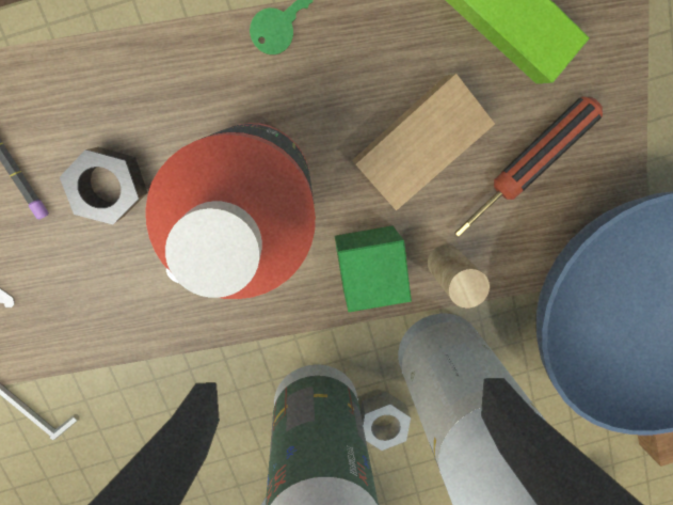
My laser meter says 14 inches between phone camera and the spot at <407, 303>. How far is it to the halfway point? That comes to 7 inches.
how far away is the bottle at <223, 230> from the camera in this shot 6.6 inches.
